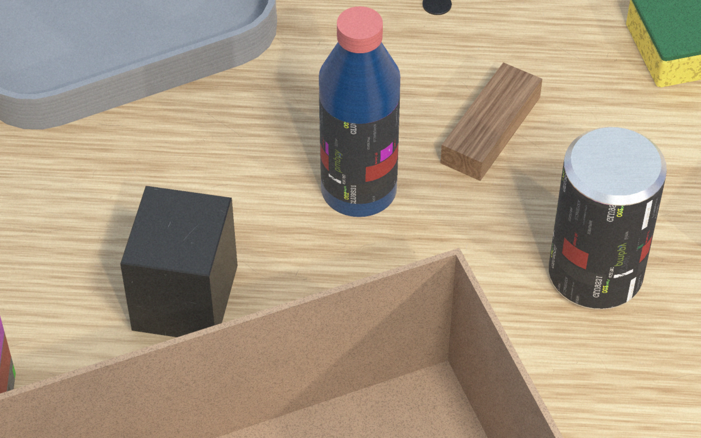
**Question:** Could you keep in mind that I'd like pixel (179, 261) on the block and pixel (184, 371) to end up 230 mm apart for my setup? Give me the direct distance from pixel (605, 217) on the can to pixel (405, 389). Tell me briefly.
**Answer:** Around 175 mm, point to point.

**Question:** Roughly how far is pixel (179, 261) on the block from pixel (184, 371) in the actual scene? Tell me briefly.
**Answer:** Roughly 94 mm.

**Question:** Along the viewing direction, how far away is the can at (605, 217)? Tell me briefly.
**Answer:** 1120 mm.

